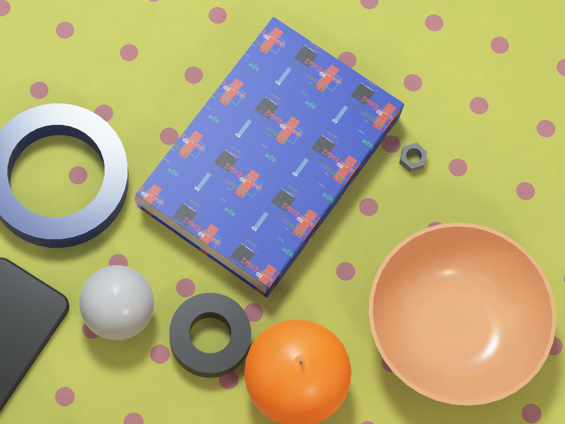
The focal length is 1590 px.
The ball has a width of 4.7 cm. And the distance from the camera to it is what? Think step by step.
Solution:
True size = 4.7 cm (your figure)
Opposite edges: (79, 302), (153, 302)
Apparent size = 153 - 79 = 74 px
Depth = focal length · true size / apparent size = 1590 · 4.7 / 74 = 101.0 cm
